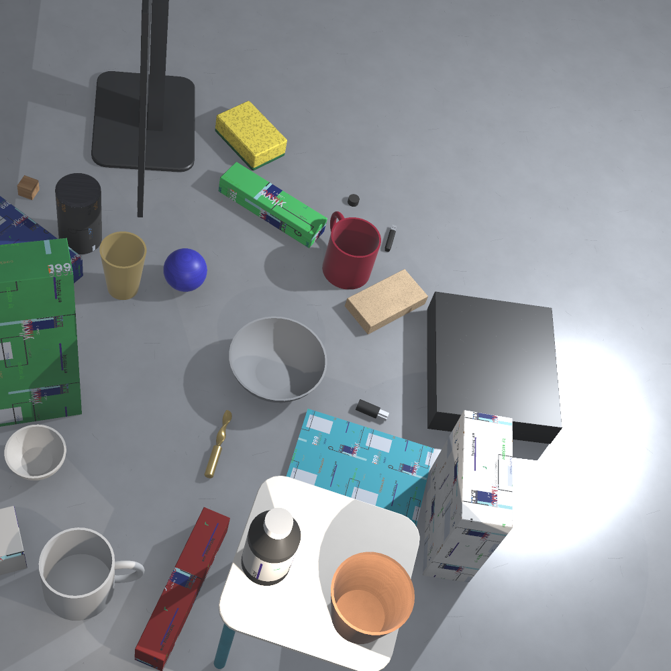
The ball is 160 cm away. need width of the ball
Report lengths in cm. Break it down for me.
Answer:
Distance ≈ 160.0 cm (your figure)
Edges: (169, 254), (200, 285)
Size in the image = √((200 − 169)² + (285 − 254)²) = 44 px
Focal length ≈ 1040 px
Actual size = distance × size in the image ÷ focal length = 160.0 × 44 ÷ 1040 = 6.8 cm
